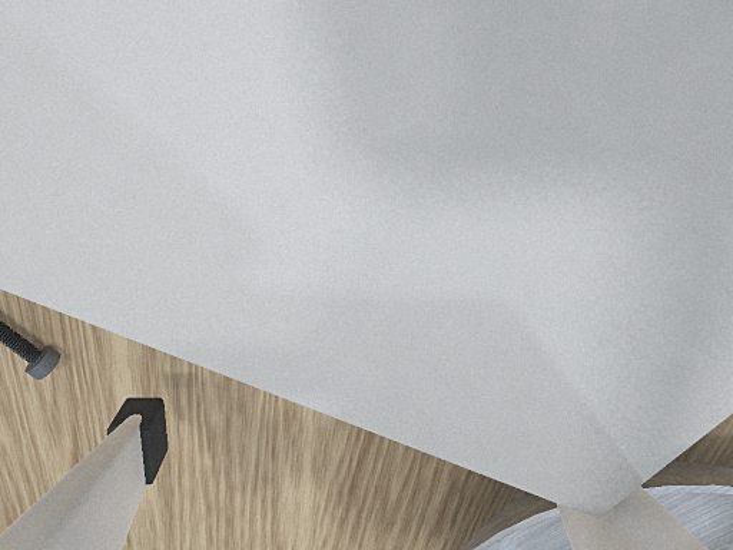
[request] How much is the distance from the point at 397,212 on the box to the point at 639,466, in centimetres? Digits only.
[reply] 7
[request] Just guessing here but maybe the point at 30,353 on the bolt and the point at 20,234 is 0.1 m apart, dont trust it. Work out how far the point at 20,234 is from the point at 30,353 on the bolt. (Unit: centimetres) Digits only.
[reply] 10.7
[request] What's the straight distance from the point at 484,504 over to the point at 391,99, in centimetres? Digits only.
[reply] 18.6
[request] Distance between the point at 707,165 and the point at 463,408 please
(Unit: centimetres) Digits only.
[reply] 5.5
